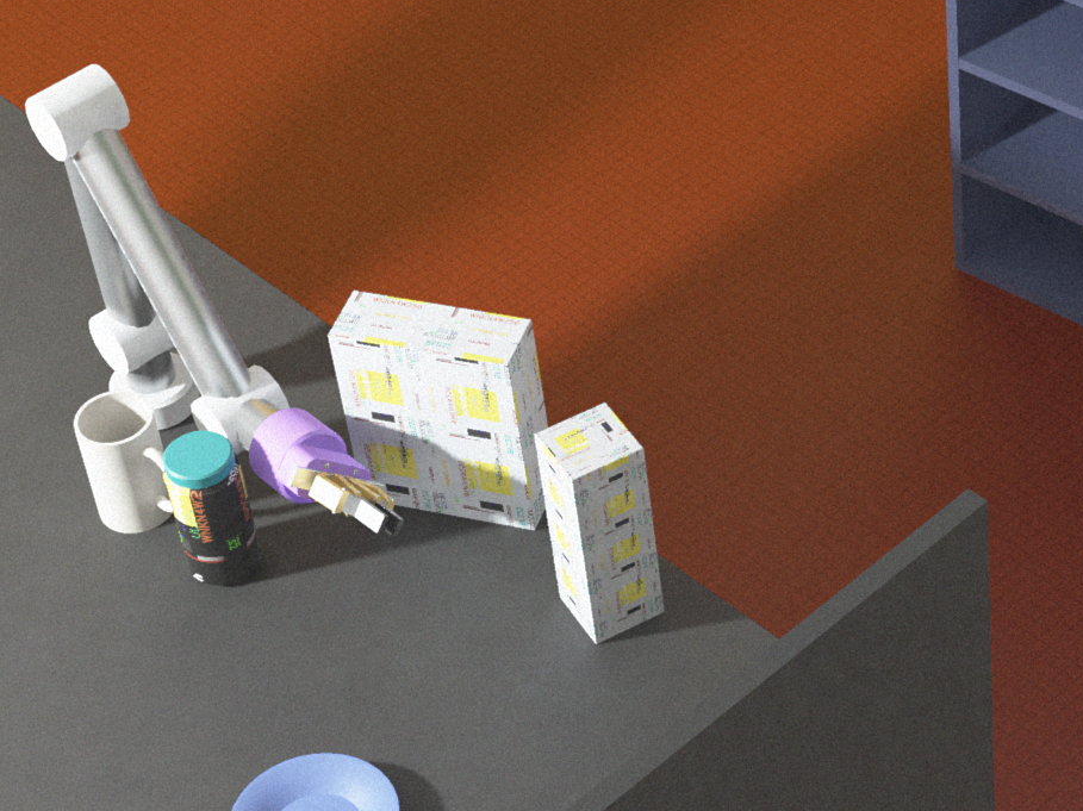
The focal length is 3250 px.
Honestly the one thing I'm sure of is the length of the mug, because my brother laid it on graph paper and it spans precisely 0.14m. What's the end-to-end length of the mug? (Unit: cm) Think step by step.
Actual size = 14.0 cm (given)
Answer: 14.0 cm
